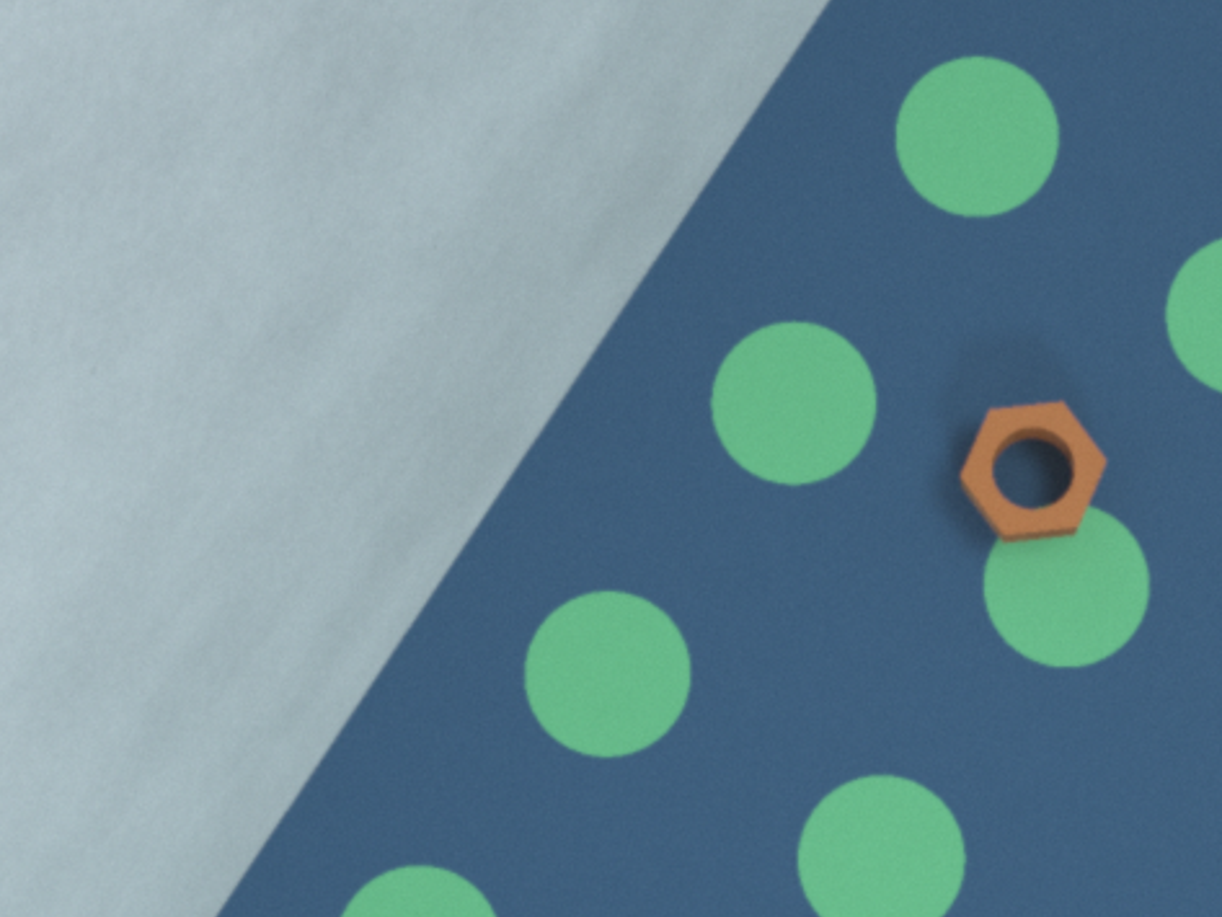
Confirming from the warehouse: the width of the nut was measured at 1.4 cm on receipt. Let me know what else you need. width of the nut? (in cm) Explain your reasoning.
Real span = 1.4 cm (given)
No estimate is needed, so the answer is 1.4 cm.
